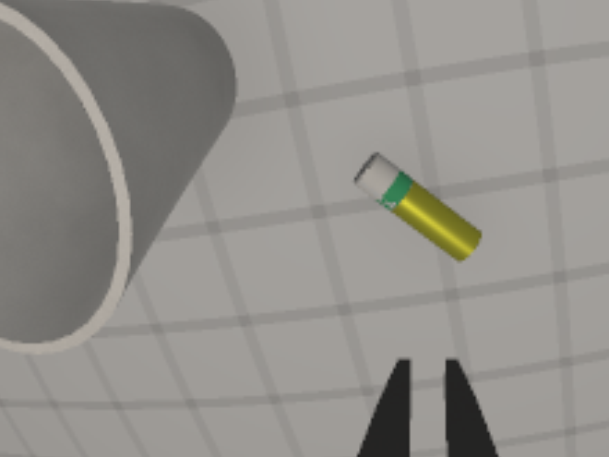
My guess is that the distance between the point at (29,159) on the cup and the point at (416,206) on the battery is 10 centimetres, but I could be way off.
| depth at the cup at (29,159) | 18.9 centimetres. |
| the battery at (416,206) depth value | 21.1 centimetres. |
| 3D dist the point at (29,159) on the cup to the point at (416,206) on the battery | 13.5 centimetres. |
